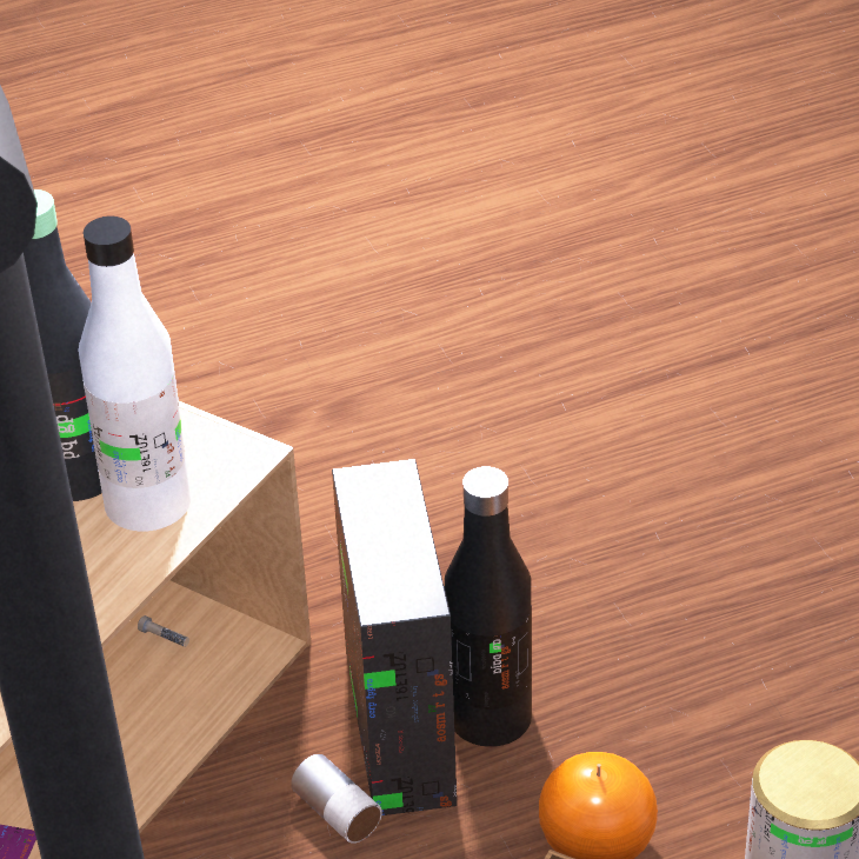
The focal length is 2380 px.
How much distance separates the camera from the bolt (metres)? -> 1.8
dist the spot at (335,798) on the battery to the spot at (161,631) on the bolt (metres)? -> 0.23
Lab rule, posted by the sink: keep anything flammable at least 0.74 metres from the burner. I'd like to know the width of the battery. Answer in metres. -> 0.03
